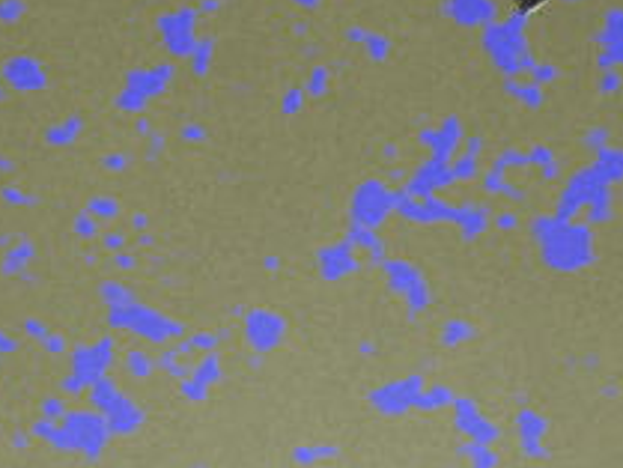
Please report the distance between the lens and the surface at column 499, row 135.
19.3 centimeters
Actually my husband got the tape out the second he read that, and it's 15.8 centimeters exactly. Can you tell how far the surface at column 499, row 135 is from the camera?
15.8 centimeters
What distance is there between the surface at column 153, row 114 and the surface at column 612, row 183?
7 centimeters
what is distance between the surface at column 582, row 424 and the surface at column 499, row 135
4.9 centimeters
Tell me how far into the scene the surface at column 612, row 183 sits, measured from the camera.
15.9 centimeters
